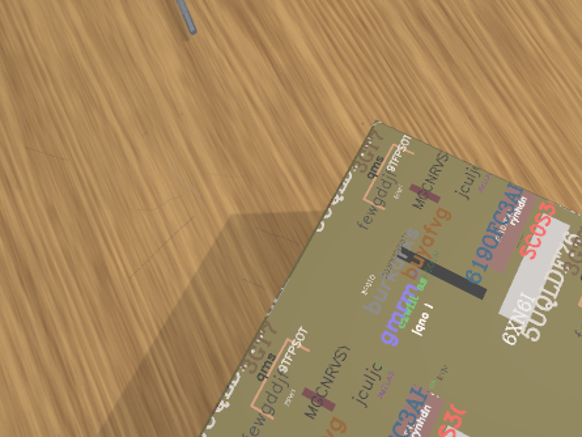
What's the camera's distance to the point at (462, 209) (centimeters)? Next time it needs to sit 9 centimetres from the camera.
13.7

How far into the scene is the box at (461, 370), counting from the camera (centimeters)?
12.4

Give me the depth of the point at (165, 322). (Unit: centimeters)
20.5

